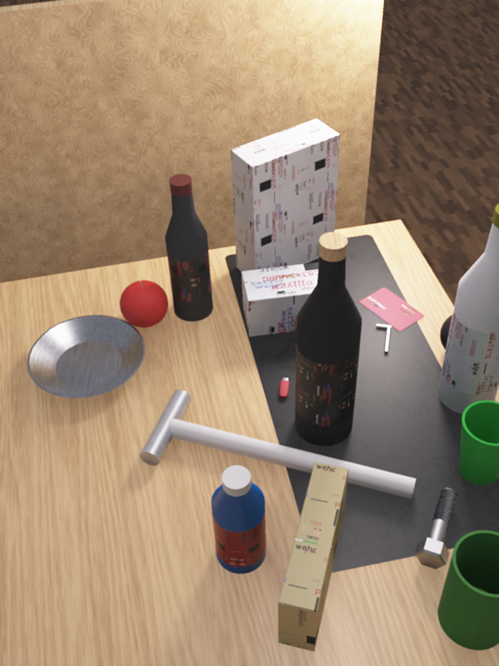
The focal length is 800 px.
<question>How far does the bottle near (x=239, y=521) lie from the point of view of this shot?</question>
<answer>83.8cm</answer>
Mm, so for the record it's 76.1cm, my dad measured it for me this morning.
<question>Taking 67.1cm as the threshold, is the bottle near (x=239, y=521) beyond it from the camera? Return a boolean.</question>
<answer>true</answer>
